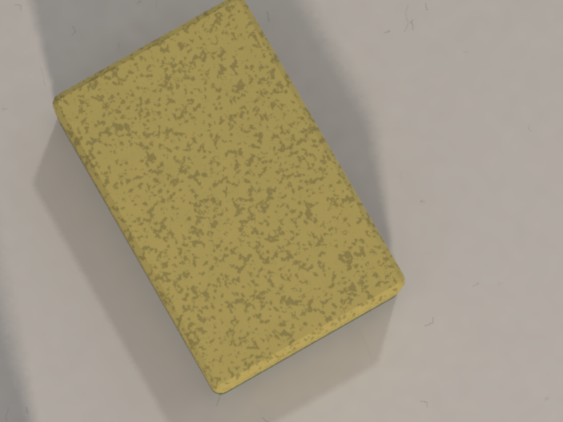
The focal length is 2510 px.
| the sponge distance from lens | 82cm |
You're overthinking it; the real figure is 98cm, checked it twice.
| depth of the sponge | 98cm |
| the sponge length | 13cm |
